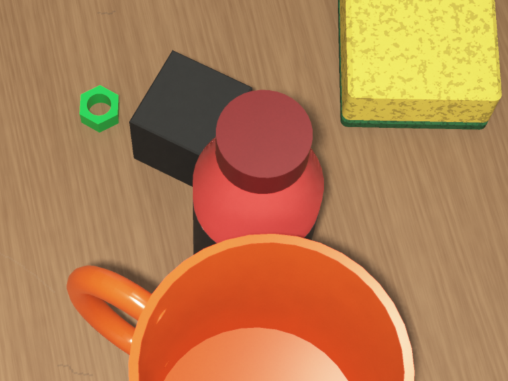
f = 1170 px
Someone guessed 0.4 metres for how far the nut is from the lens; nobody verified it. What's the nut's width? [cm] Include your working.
Depth ≈ 49.3 cm
Endpoints: (80, 108), (118, 109)
Size in pixels = sqrt((118 - 80)^2 + (109 - 108)^2) = 38 px
True size = depth * size in pixels / focal length = 49.3 * 38 / 1170 = 1.6 cm
